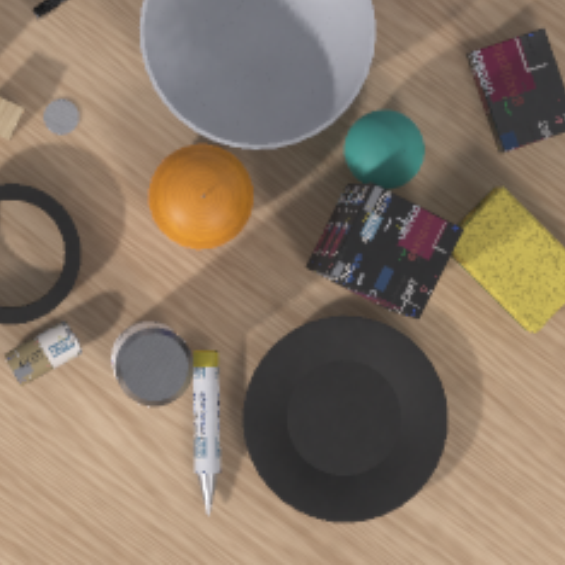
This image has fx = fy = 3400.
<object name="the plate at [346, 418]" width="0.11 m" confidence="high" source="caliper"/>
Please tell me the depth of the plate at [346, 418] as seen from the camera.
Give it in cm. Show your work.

Physical size = 11.0 cm (as stated)
Endpoints: (273, 347), (418, 492)
Size in the image = sqrt((418 - 273)^2 + (492 - 347)^2) = 205 px
Depth = focal length * physical size / size in the image = 3400 * 11.0 / 205 = 182.4 cm
